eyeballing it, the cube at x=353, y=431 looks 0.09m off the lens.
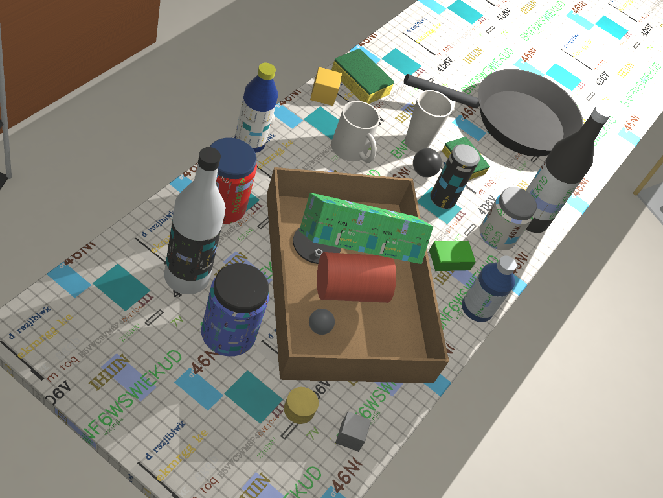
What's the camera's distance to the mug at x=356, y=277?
~1.42m
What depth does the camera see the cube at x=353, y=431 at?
~1.32m
